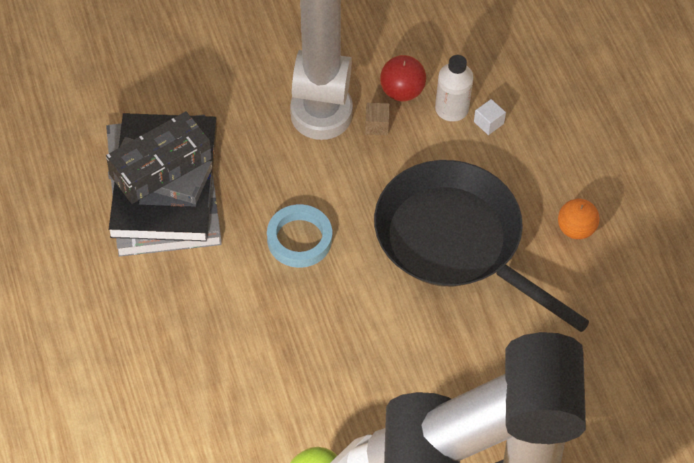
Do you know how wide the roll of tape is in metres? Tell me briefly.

Width-wise, the roll of tape comes in at 0.1 metres.

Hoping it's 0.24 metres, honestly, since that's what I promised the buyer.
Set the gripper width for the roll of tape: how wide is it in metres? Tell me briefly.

Width-wise, the roll of tape comes in at 0.1 metres.

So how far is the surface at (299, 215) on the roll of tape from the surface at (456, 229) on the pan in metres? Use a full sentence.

The straight-line distance between the surface at (299, 215) on the roll of tape and the surface at (456, 229) on the pan is 0.26 metres.

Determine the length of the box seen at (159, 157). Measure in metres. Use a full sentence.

The overall length of the box seen at (159, 157) works out to 0.16 metres.

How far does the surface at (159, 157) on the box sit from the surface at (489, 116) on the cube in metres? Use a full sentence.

A straight line from the surface at (489, 116) on the cube to the surface at (159, 157) on the box would be 0.57 metres long.

